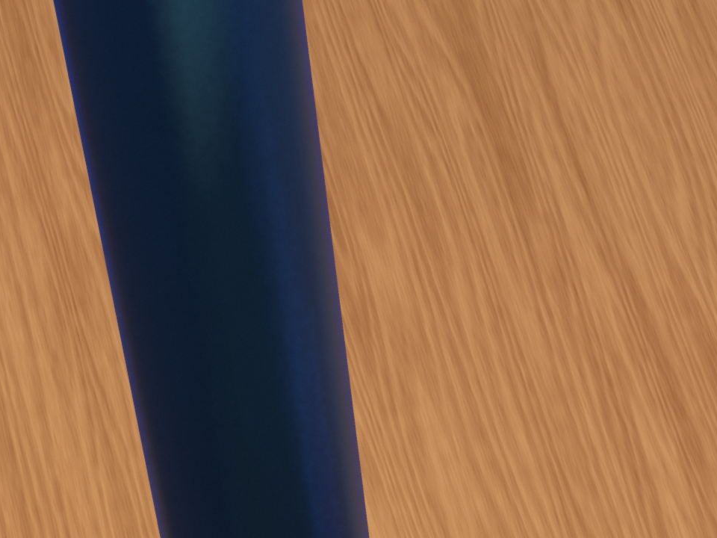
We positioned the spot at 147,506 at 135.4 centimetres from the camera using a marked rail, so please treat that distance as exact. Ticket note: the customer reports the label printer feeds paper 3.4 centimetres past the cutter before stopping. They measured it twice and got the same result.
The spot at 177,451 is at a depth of 83.6 centimetres.
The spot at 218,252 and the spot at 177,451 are 7.8 centimetres apart.
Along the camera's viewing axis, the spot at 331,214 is 142.4 centimetres out.
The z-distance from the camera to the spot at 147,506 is 135.4 centimetres.
